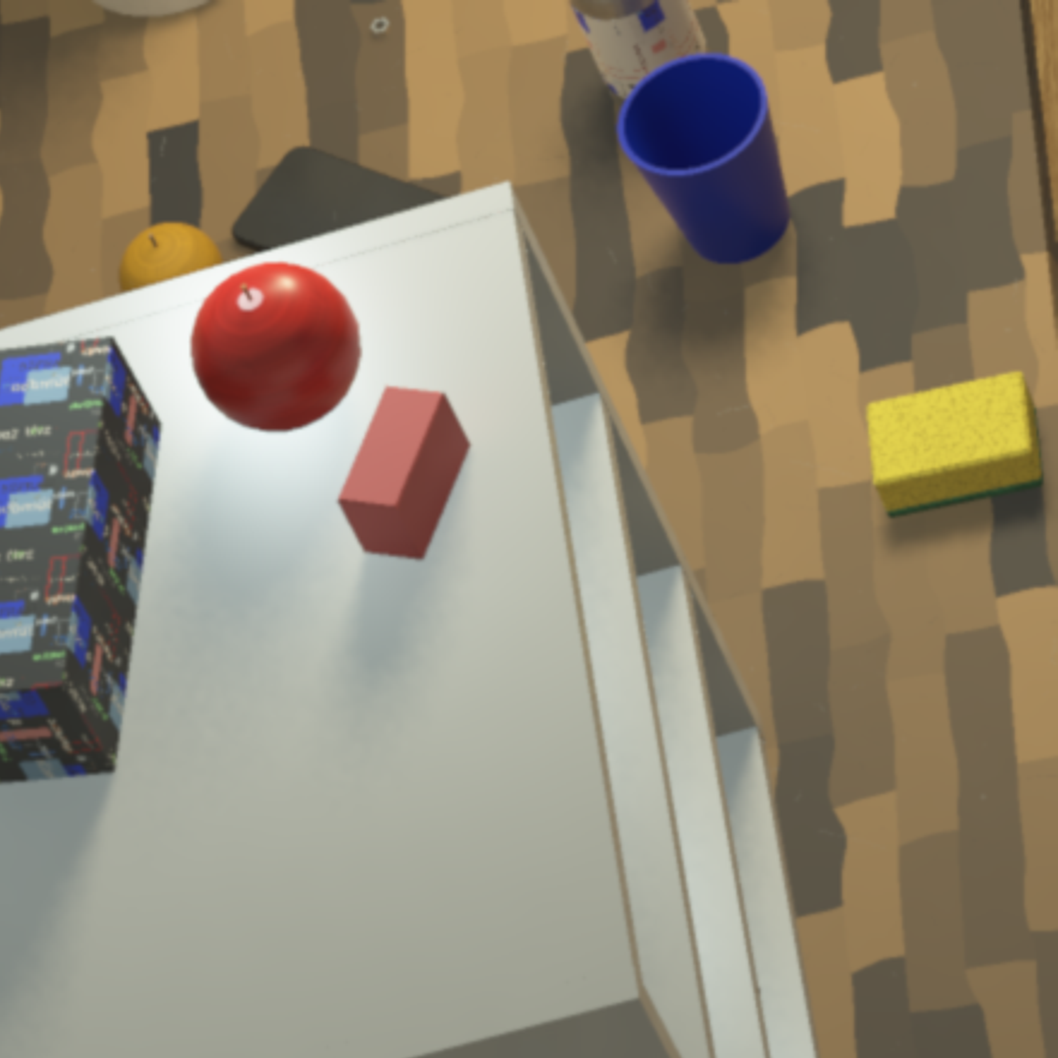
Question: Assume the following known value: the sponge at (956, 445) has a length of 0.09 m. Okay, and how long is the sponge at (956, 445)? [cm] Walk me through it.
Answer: Physical span = 9.0 cm (as stated)
There's nothing to calculate: the length is 9.0 cm.
